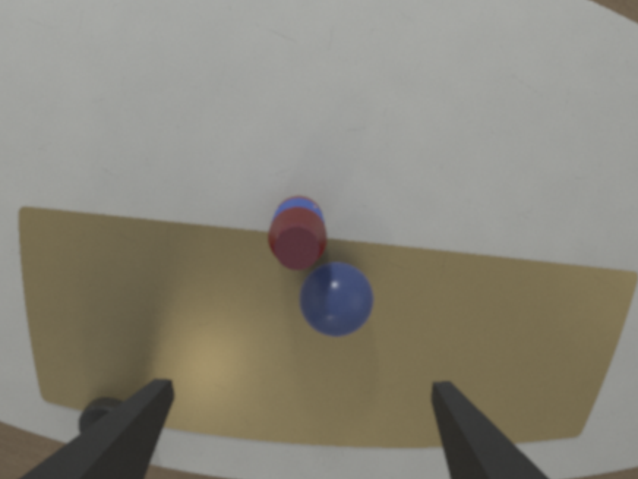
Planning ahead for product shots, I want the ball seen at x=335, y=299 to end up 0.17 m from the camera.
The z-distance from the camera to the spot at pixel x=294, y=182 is 0.37 m.
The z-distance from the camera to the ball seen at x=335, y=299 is 0.33 m.
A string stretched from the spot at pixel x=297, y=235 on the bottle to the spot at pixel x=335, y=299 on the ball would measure 0.08 m.
